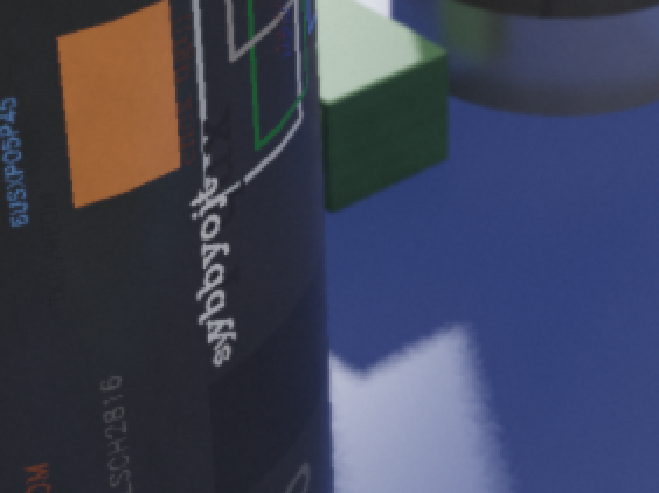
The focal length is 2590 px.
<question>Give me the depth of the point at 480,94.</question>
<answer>roughly 346 millimeters</answer>
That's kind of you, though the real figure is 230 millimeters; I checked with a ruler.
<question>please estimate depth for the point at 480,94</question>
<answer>230 millimeters</answer>
